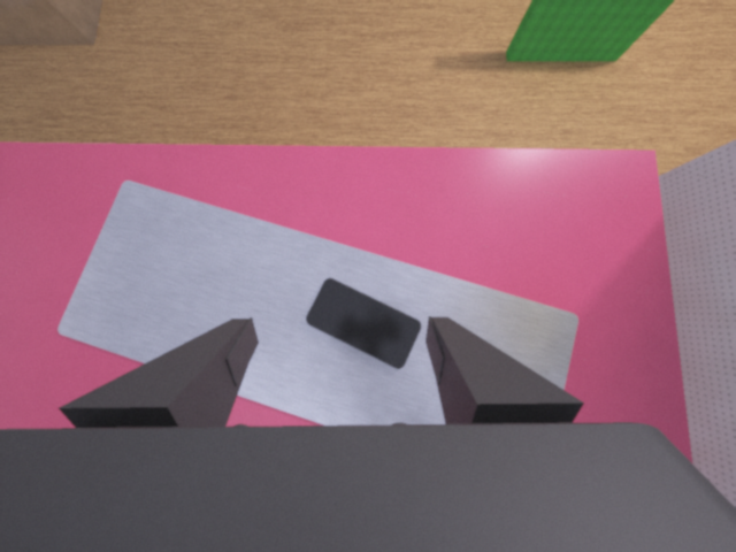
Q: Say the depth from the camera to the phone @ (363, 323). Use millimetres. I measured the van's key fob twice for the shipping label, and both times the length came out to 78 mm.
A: I'd say 348 mm.
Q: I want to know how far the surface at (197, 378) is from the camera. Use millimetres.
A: I'd estimate 72 mm.
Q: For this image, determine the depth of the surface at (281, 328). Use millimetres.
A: Around 358 mm.
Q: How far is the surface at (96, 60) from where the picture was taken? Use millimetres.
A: About 1455 mm.
